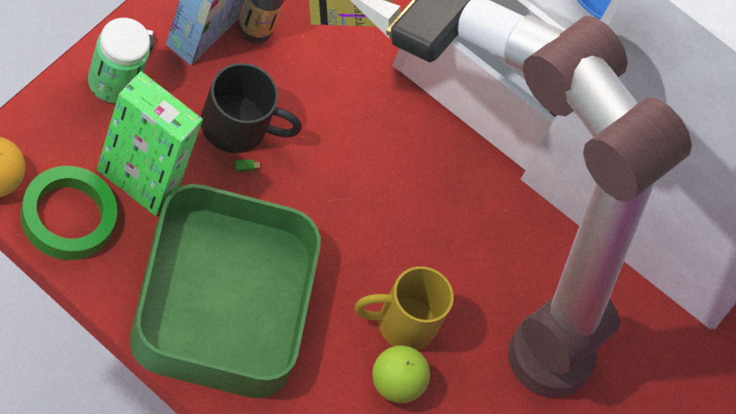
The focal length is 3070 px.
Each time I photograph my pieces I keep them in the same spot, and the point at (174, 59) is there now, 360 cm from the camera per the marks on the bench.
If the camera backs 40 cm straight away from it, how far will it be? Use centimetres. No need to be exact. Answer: 400
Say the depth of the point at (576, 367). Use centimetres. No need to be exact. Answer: 349
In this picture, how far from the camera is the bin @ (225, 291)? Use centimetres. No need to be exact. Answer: 348
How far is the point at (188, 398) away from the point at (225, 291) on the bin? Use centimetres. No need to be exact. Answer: 14
